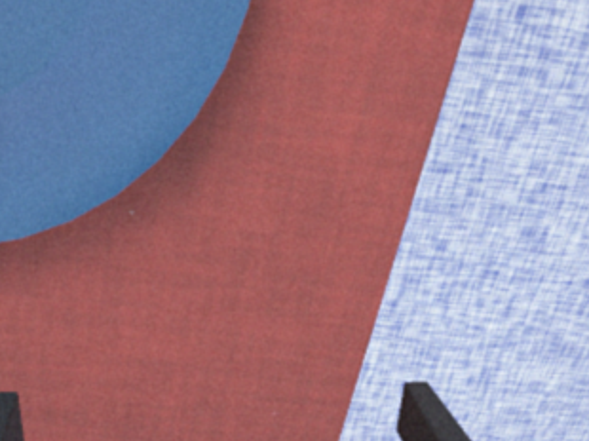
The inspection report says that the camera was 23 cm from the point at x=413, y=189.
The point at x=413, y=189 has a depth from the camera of 23 cm.
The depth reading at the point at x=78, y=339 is 22.5 cm.
